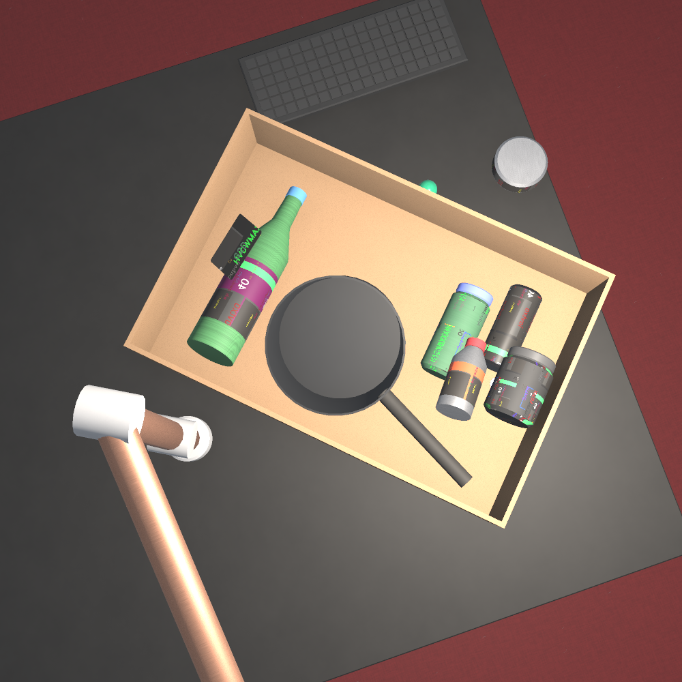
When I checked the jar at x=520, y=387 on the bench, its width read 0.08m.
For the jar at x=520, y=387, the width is 0.08m.
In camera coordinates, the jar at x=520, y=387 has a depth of 1.28m.
